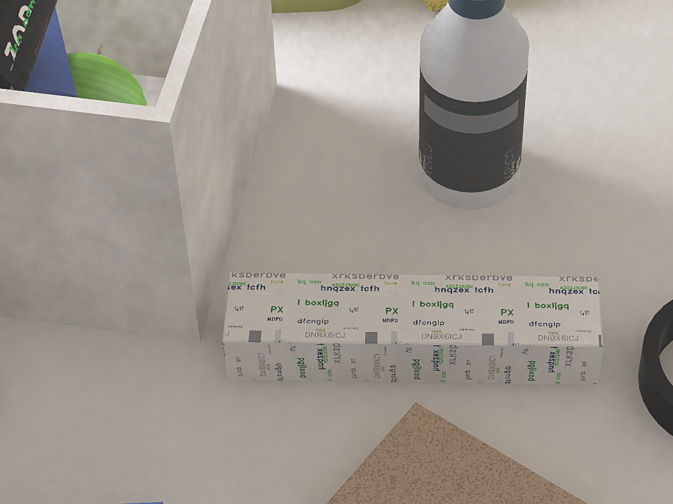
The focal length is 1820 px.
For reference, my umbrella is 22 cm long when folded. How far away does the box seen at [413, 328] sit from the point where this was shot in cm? 94 cm
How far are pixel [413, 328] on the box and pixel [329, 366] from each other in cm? 4.9 cm
